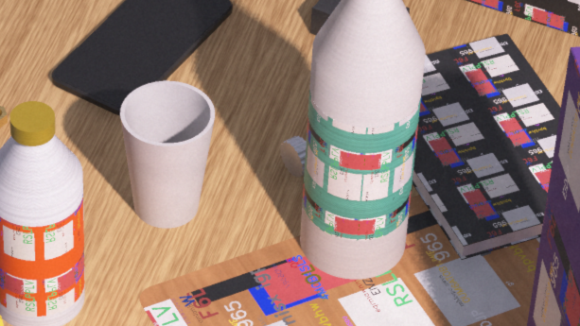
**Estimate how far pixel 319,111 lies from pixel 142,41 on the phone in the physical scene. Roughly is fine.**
Roughly 1 foot.

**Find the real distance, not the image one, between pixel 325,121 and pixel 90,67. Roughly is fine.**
About 1 foot apart.

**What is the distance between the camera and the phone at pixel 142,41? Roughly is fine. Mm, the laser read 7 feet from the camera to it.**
7 feet from the camera.

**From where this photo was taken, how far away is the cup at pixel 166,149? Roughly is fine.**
6 feet.

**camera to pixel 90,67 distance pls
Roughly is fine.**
That's 7 feet.

